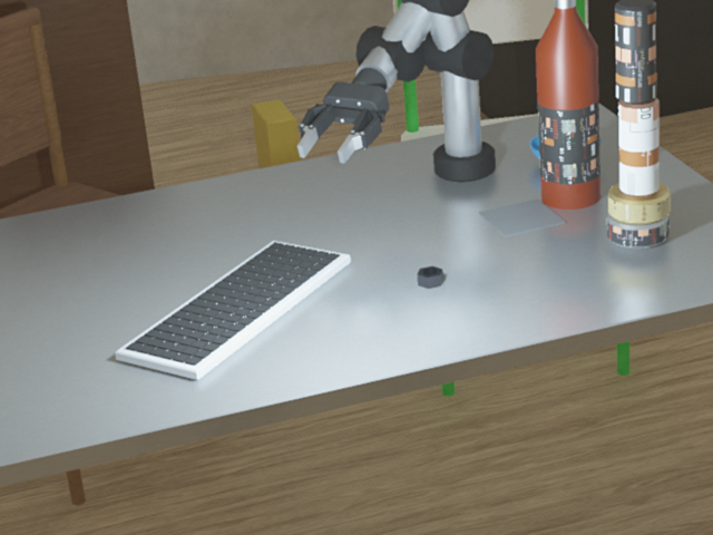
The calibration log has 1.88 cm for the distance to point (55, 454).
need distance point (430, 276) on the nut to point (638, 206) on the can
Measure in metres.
roughly 0.3 meters
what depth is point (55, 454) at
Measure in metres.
Roughly 1.88 meters. The 1.88 cm figure must have the wrong number or unit.
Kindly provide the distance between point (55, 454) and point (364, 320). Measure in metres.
roughly 0.45 meters
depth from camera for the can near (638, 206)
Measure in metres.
roughly 2.21 meters
